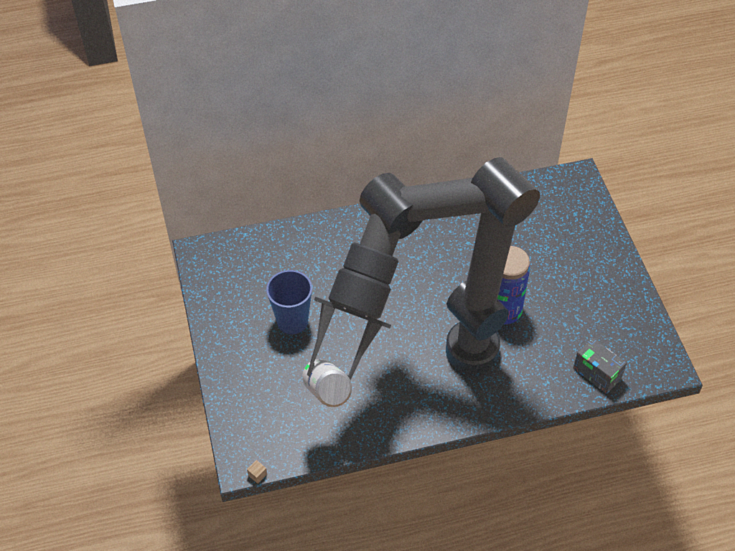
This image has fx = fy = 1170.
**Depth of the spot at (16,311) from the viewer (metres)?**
2.84

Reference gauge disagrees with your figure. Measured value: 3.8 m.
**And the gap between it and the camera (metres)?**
3.8

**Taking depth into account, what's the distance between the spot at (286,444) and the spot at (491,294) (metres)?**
0.54

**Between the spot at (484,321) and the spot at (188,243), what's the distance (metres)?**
0.79

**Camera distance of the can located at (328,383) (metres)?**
2.2

